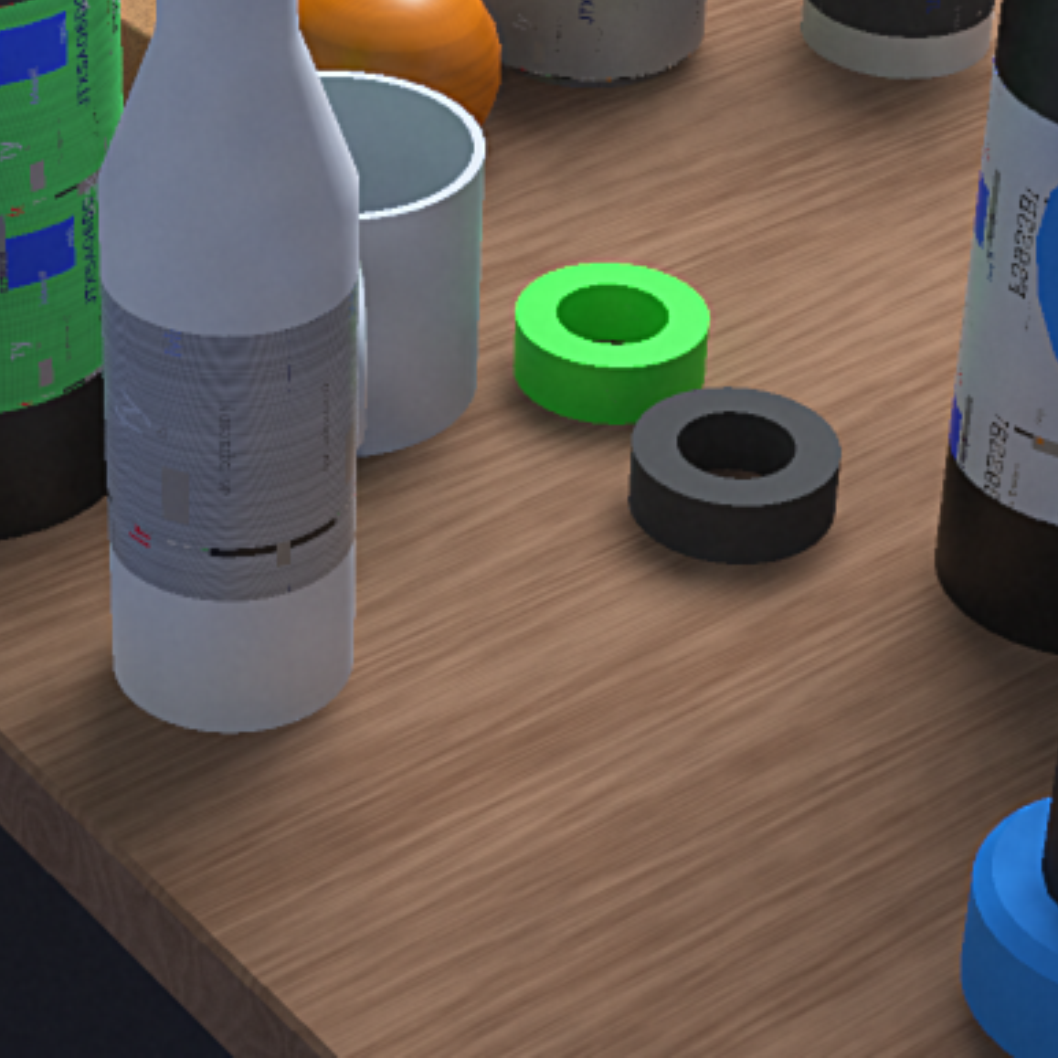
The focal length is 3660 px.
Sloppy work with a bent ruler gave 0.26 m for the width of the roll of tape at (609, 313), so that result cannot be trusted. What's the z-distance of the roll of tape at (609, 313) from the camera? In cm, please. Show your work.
Actual size ~ 5.2 cm
Opposite edges: (517, 337), (706, 349)
Apparent size = sqrt((706 - 517)**2 + (349 - 337)**2) = 189 px
Depth = focal length * actual size / apparent size = 3660 * 5.2 / 189 = 100.7 cm
